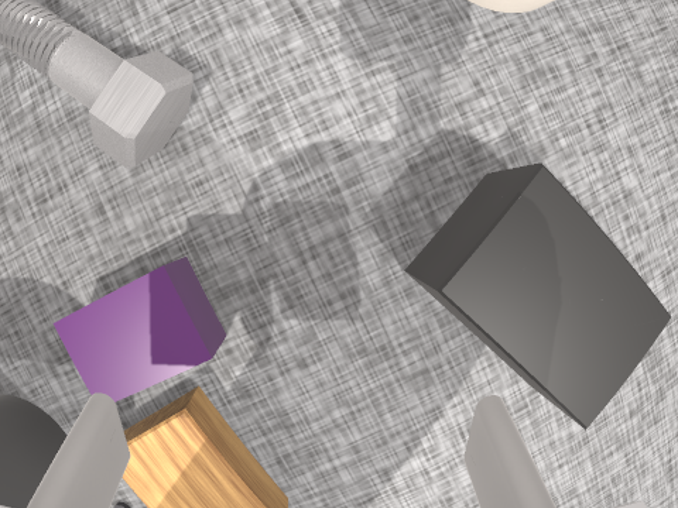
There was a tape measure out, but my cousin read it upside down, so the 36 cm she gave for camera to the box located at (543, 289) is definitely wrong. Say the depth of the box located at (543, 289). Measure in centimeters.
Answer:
12 cm
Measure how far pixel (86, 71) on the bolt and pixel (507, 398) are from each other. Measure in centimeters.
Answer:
18 cm
